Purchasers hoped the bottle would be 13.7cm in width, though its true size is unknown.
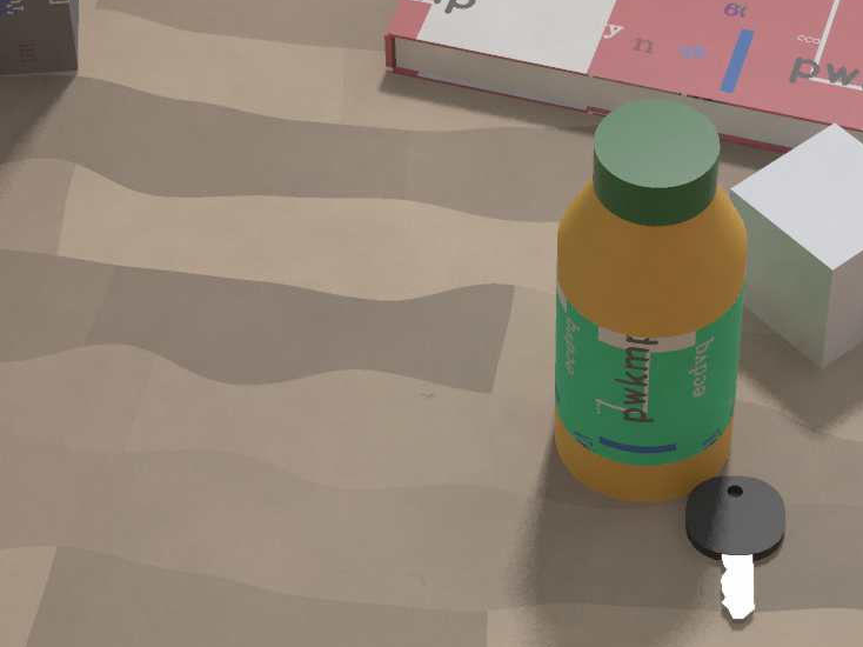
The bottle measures 4.6cm across.
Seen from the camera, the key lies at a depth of 78.3cm.
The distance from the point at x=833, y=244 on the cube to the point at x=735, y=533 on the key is 8.1cm.
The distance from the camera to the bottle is 73.9cm.
